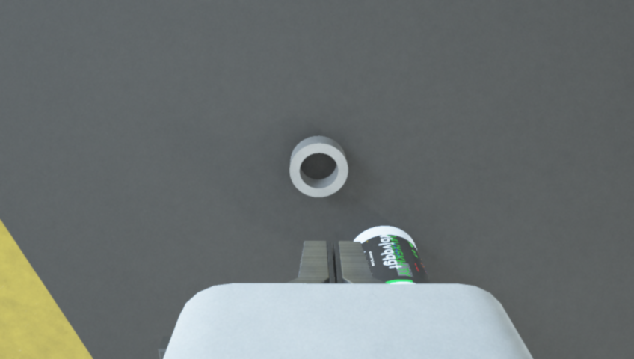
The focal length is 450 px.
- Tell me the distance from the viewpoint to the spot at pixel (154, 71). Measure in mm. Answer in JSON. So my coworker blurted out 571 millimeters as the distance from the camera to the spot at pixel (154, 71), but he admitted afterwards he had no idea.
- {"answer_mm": 356}
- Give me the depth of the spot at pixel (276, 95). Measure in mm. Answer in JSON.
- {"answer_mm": 366}
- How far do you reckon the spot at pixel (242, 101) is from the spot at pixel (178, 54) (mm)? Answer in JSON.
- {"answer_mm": 60}
